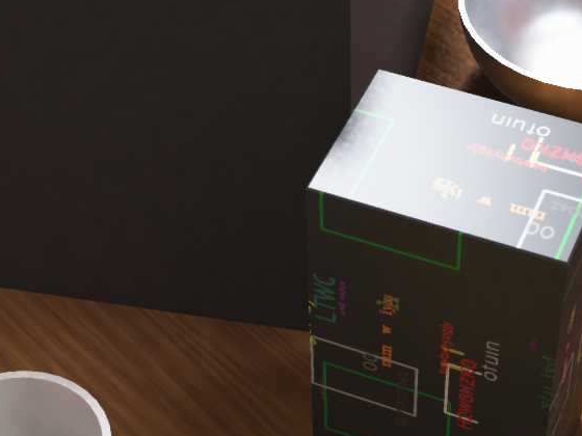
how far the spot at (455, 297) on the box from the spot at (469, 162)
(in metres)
0.047 metres.
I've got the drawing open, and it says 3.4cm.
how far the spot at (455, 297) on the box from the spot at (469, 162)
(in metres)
0.034 metres.
